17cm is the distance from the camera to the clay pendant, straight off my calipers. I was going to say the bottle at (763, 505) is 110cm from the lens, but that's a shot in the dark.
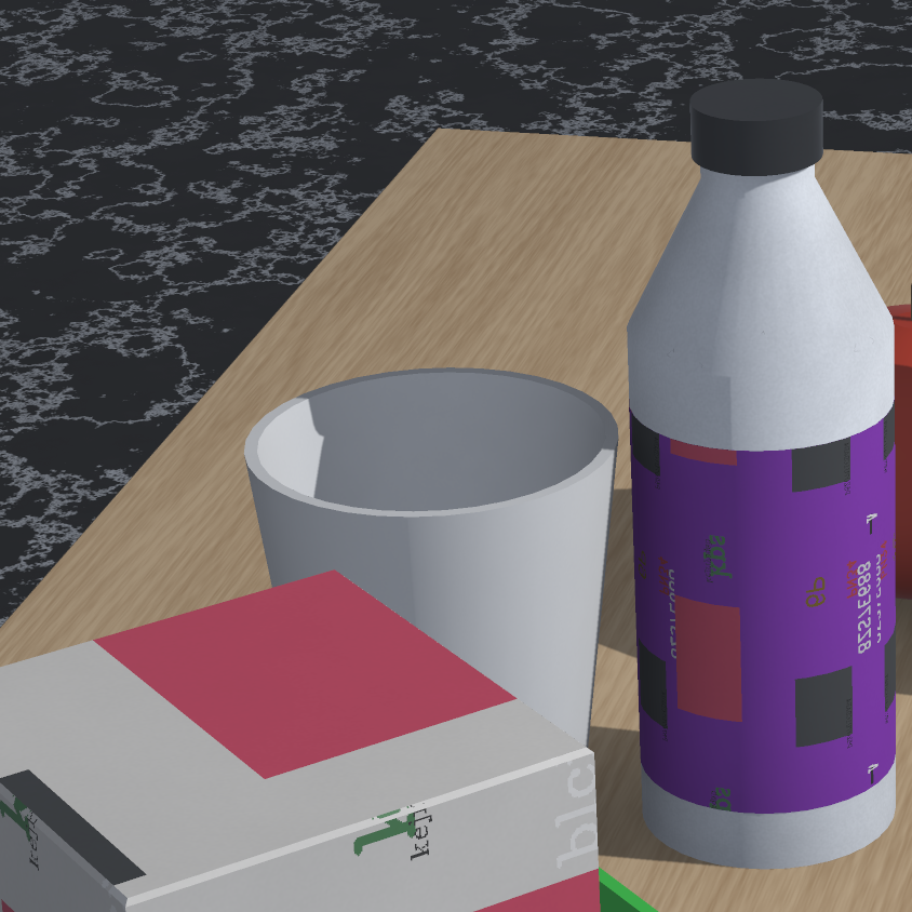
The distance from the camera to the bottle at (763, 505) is 91cm.
